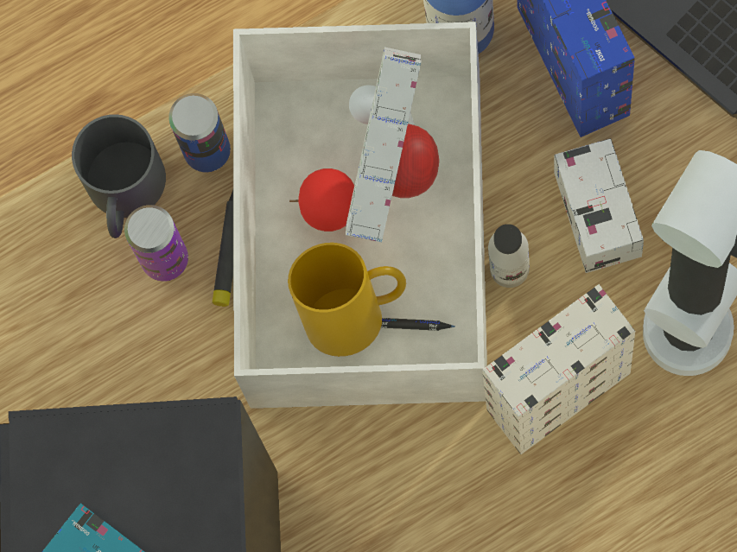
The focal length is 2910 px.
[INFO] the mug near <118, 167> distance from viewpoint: 3.26 m.
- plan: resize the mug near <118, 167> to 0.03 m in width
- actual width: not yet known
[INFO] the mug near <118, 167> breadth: 0.09 m.
